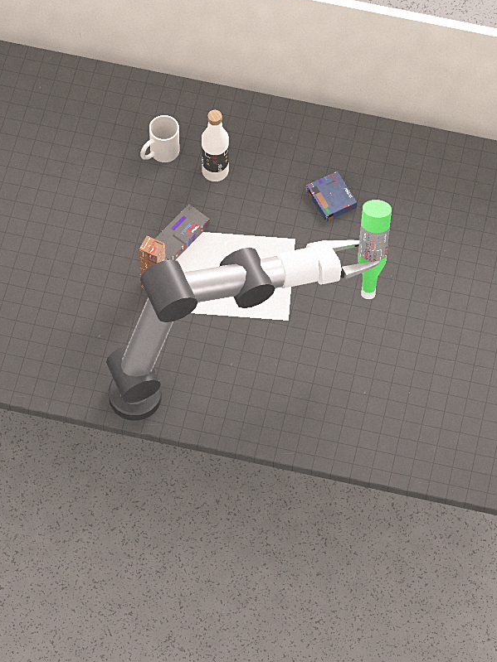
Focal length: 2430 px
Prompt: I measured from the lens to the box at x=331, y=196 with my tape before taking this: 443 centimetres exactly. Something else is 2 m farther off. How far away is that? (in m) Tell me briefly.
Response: That comes to 6.43 m.

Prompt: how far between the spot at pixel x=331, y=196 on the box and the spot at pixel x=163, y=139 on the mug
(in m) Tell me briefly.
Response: 0.32 m

